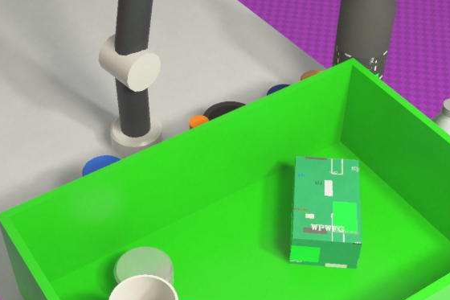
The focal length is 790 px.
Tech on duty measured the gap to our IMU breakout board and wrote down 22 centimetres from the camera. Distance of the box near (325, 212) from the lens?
about 117.1 centimetres

